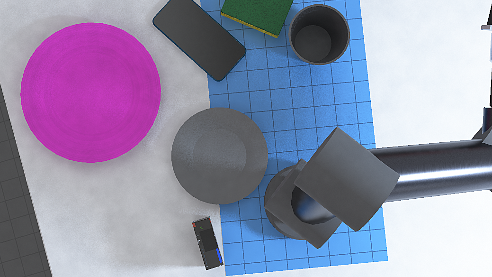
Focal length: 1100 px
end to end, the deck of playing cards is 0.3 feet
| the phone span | 0.5 feet. |
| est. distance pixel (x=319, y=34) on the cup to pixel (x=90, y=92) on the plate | 1.2 feet. |
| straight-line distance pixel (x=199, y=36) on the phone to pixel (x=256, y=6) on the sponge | 0.3 feet. |
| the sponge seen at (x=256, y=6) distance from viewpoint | 5.6 feet. |
